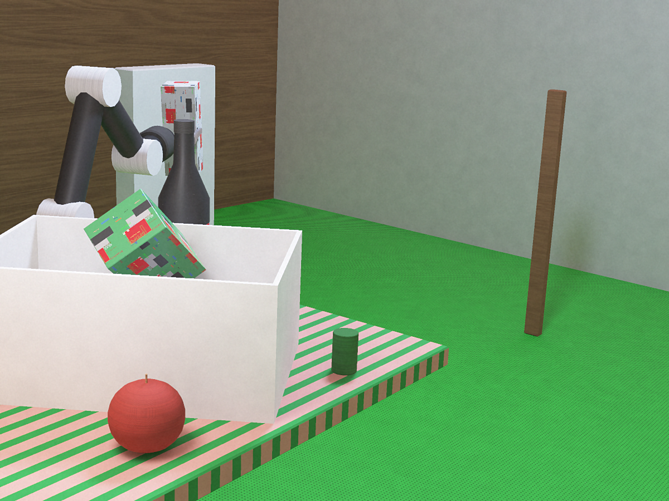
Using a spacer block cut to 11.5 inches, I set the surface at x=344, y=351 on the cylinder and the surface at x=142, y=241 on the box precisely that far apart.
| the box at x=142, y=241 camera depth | 44.4 inches. |
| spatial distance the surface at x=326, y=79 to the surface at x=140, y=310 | 153.2 inches. |
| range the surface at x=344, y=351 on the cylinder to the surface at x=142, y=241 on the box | 11.5 inches. |
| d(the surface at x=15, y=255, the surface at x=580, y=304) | 108.6 inches. |
